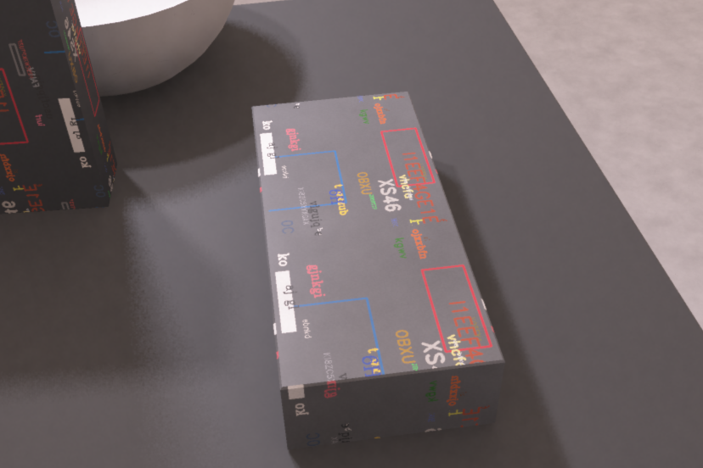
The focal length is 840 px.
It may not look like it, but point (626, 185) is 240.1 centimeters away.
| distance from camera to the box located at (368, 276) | 46.4 centimeters. |
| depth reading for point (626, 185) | 240.1 centimeters. |
